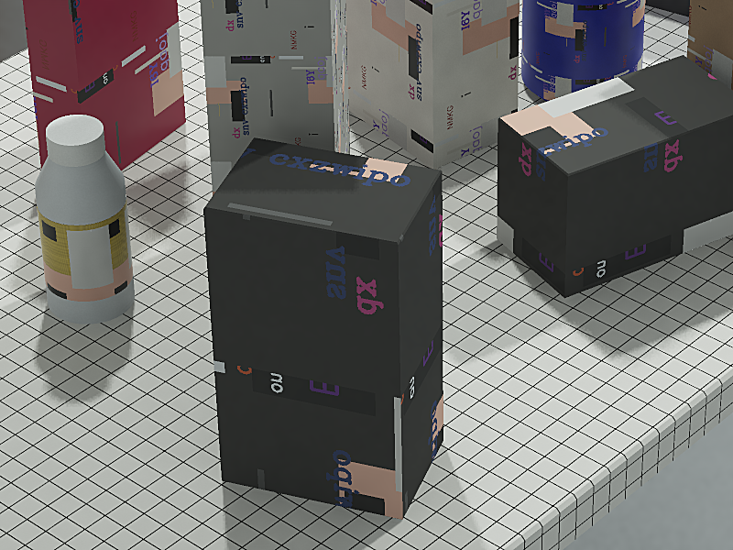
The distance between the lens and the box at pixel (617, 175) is 1.4 m.
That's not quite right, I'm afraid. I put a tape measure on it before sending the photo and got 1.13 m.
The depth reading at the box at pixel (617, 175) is 1.13 m.
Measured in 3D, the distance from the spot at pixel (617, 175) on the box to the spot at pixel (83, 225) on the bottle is 0.23 m.
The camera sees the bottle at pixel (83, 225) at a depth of 1.11 m.
